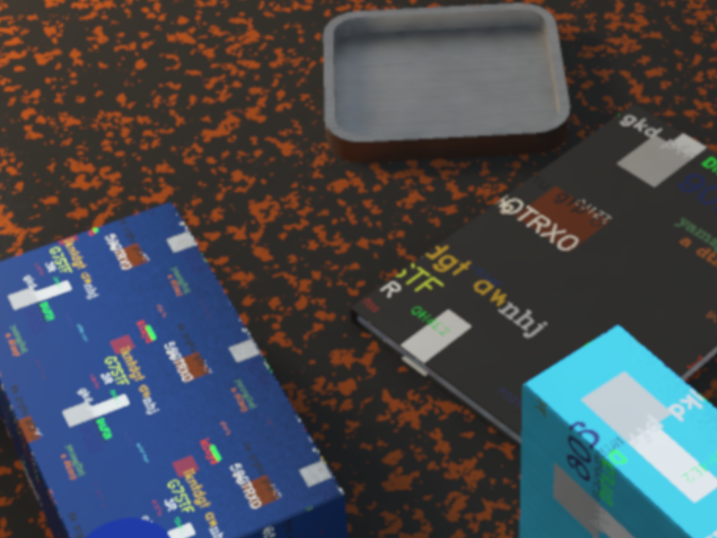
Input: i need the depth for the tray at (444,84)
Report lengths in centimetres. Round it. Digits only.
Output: 88
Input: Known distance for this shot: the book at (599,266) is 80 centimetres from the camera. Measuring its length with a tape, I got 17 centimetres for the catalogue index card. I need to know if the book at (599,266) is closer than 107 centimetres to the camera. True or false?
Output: True
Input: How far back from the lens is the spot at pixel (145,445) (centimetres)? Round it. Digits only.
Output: 67
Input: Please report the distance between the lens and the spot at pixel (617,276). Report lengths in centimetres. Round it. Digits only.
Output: 80
